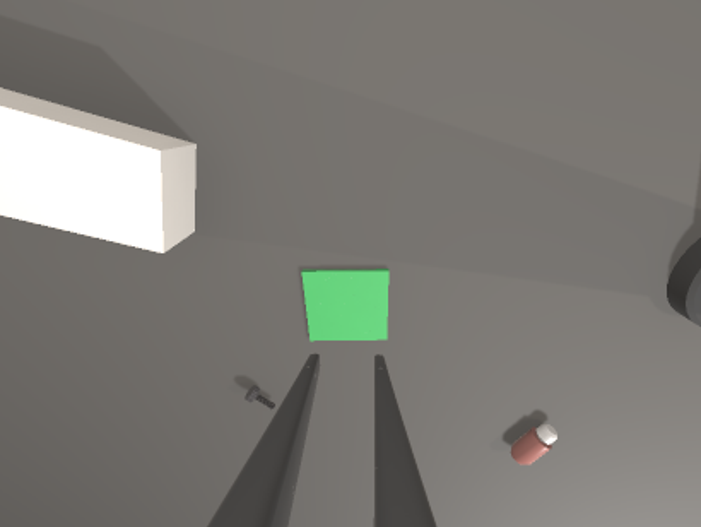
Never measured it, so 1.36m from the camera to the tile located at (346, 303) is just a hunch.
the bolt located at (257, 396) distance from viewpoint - 0.28m
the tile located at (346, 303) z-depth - 0.246m
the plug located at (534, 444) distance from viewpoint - 0.286m
